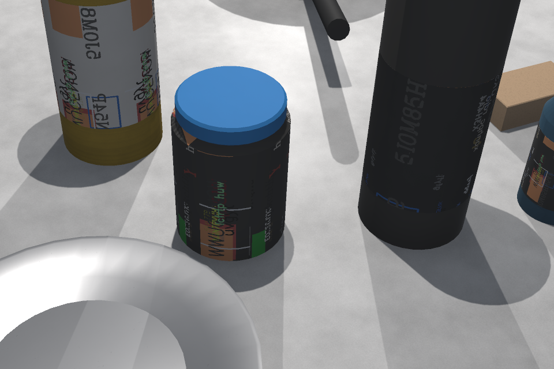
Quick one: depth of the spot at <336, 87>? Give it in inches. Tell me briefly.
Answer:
Close to 32.6 in.
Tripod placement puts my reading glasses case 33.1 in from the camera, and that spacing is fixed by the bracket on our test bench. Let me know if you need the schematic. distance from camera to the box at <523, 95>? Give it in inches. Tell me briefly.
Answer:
Depth: 30.6 in.
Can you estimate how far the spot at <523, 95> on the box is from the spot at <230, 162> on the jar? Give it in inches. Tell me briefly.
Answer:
roughly 13.3 in
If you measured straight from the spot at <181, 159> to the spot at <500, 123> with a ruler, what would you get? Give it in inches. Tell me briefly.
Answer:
roughly 13.2 in
